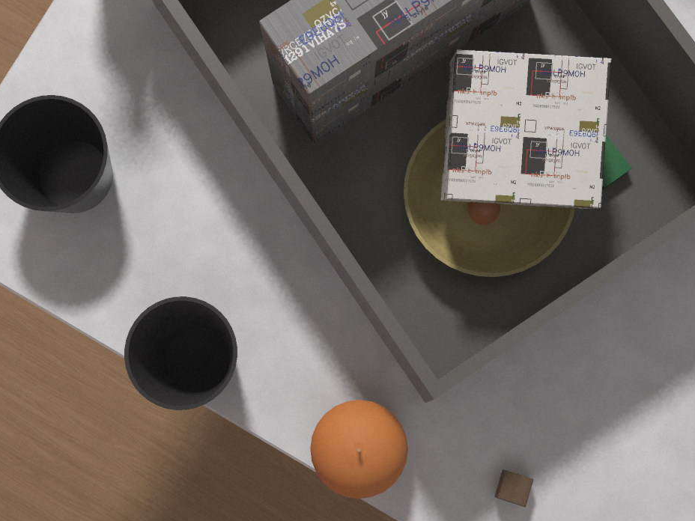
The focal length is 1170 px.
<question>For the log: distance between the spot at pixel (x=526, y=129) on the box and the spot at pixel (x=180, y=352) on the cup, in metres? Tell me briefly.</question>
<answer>About 0.325 meters apart.</answer>
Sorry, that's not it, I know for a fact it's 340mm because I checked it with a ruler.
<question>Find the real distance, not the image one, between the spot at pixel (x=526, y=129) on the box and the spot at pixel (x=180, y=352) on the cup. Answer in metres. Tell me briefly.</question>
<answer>Straight line: 0.34 meters.</answer>
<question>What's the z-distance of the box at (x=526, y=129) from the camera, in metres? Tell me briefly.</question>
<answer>0.873 meters.</answer>
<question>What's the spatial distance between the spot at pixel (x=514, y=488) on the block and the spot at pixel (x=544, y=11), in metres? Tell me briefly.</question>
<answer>0.408 meters</answer>
